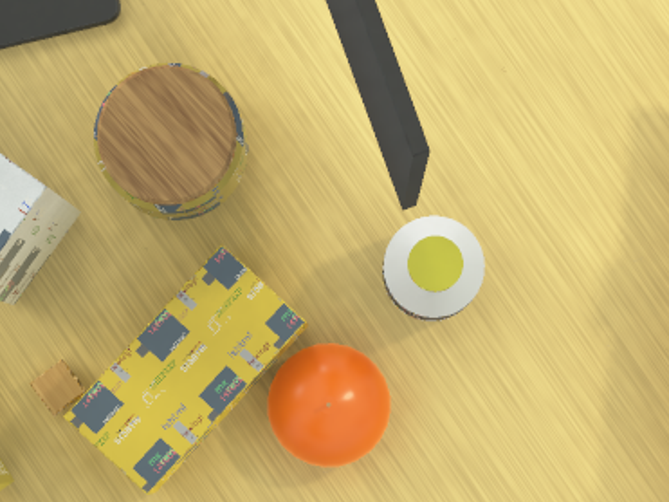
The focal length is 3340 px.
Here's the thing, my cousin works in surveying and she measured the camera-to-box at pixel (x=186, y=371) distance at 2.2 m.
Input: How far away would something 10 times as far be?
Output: 22 m
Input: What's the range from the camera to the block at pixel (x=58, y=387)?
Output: about 2.27 m
